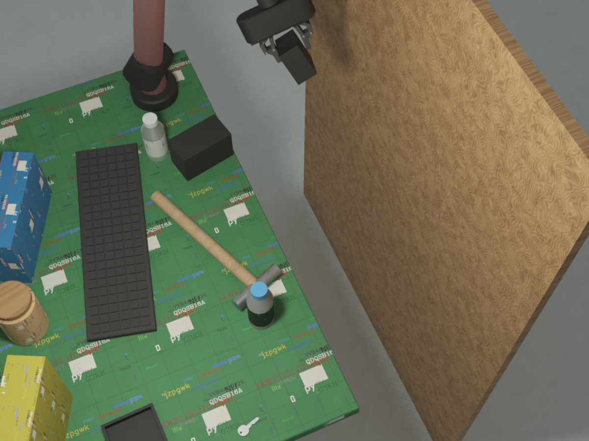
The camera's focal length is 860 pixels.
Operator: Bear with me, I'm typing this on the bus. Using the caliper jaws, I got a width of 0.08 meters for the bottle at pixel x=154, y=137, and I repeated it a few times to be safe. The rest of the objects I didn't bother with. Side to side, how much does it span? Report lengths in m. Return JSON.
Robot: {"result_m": 0.08}
